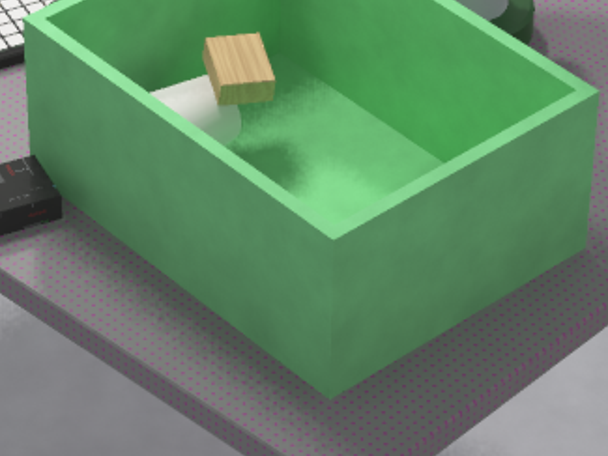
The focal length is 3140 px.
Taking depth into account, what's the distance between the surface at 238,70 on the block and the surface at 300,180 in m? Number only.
0.12
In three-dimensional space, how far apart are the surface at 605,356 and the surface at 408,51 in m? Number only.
1
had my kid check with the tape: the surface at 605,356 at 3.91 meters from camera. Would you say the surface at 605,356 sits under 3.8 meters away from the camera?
No
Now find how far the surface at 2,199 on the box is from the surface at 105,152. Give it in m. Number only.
0.12
